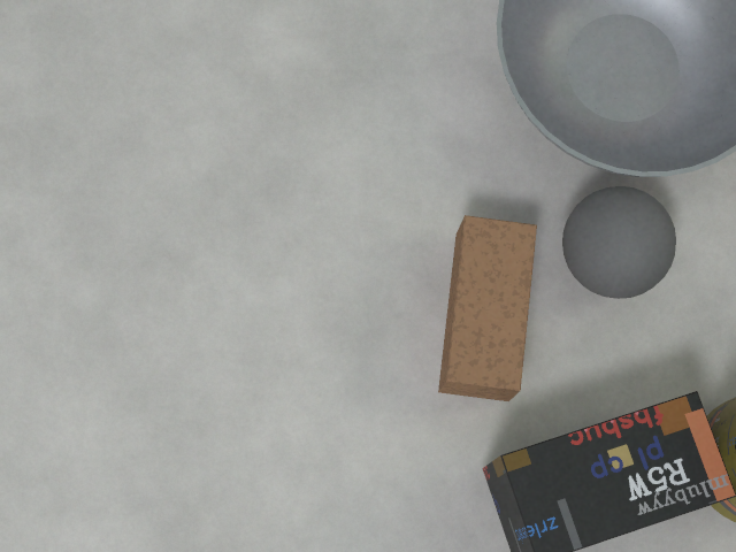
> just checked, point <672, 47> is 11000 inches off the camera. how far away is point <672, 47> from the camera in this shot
11000 inches can't be right. It looks like about 37.7 inches.
